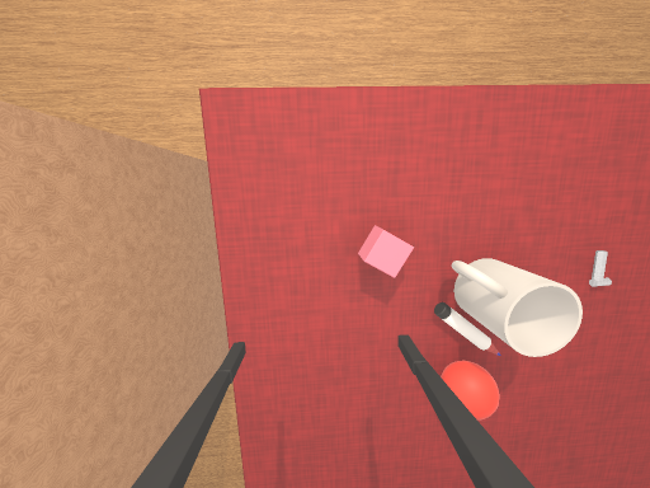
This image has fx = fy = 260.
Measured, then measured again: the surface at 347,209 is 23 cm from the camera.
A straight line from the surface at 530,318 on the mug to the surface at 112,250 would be 51 cm long.
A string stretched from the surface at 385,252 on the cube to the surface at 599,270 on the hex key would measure 22 cm.
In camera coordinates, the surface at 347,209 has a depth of 23 cm.
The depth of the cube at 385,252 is 21 cm.
